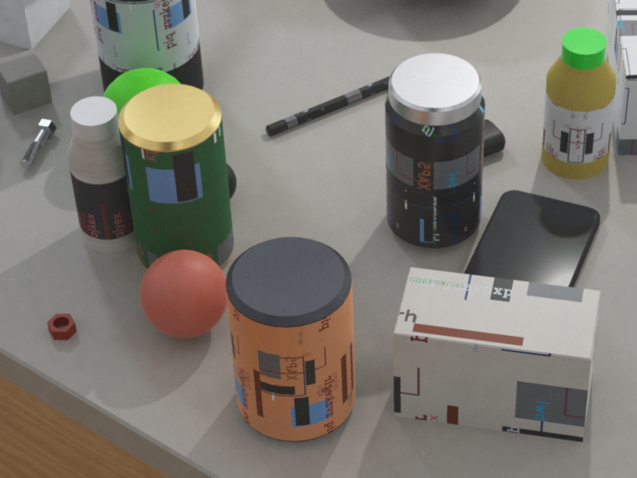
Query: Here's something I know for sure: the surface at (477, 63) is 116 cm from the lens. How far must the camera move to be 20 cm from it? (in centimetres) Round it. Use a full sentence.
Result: That comes to 96 cm.
